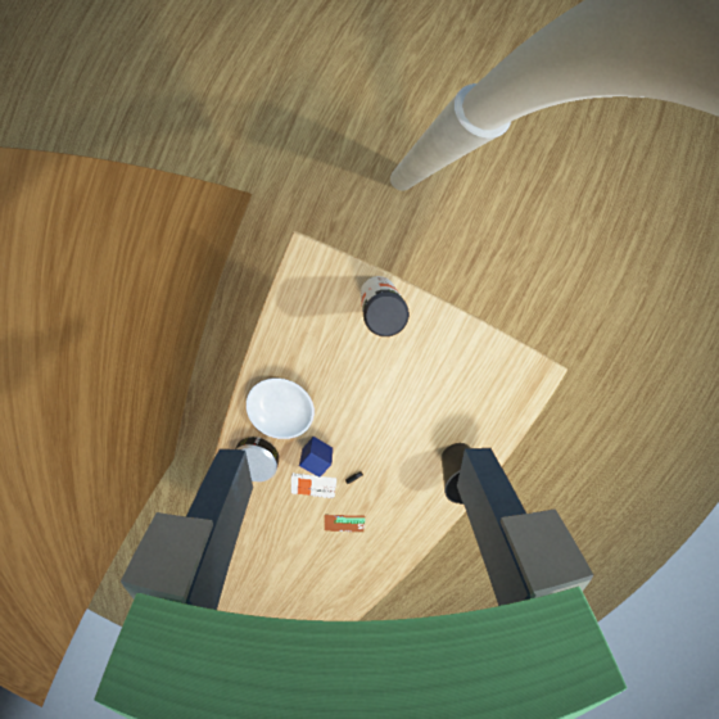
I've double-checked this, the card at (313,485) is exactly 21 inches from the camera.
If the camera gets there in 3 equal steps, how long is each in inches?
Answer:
7 inches
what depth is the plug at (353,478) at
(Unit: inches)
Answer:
20.4 inches
